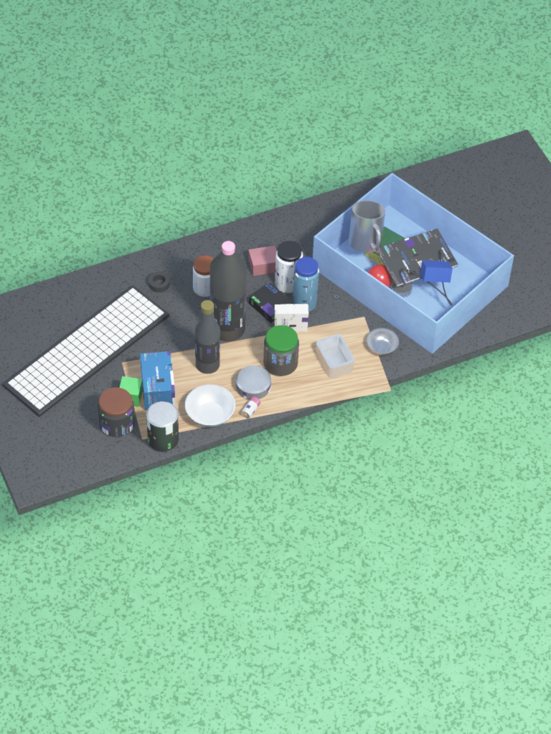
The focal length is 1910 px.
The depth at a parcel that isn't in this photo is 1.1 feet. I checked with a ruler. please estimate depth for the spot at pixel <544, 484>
17.8 feet
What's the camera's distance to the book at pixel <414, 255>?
15.7 feet
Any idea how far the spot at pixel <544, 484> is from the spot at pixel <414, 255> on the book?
3.2 feet
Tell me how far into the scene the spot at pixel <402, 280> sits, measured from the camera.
15.5 feet
